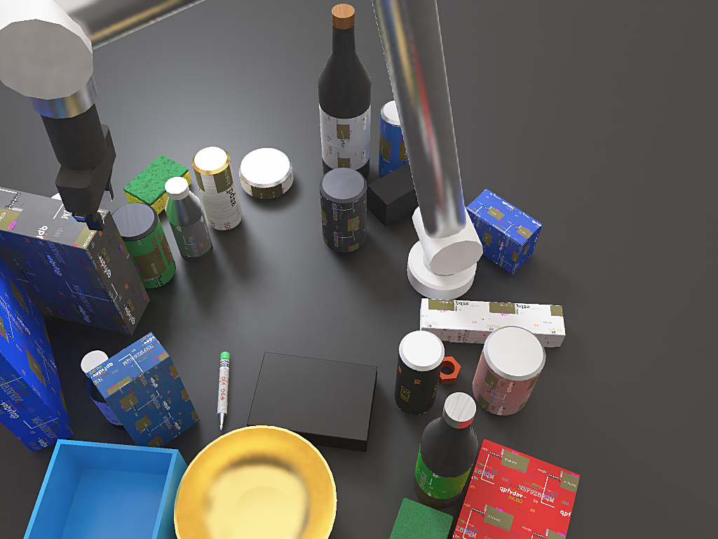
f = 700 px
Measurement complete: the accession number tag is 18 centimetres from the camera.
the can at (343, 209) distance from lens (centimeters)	97
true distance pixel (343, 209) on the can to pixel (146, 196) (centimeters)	32
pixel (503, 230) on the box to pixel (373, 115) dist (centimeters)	37
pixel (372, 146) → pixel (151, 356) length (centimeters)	58
